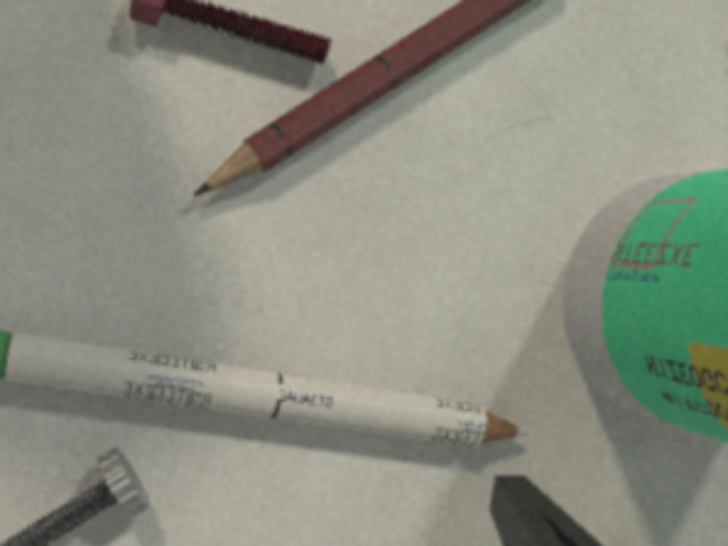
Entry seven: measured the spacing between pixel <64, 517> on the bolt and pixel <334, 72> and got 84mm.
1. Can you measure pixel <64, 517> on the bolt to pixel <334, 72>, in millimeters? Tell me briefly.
I get 84mm.
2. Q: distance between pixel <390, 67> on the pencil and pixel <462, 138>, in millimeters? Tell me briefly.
Straight line: 19mm.
